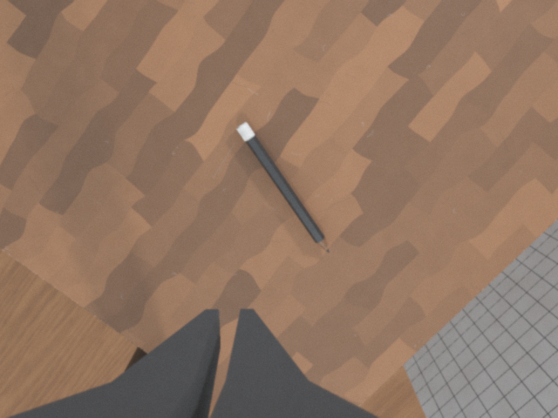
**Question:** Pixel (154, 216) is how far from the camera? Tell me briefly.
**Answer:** Around 38.6 centimetres.

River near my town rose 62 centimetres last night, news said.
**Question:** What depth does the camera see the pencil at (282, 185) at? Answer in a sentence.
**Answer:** The depth is 36.9 centimetres.

